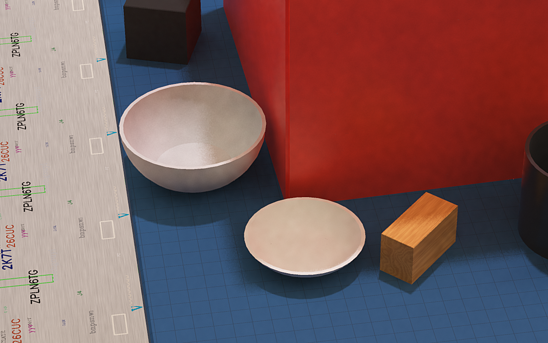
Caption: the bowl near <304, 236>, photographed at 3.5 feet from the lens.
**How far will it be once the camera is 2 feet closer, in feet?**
It works out to 1.5 feet.

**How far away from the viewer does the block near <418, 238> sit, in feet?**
That's 3.4 feet.

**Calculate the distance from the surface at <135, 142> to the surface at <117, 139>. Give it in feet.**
I get 3.2 feet.

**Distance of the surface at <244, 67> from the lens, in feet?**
Depth: 3.9 feet.

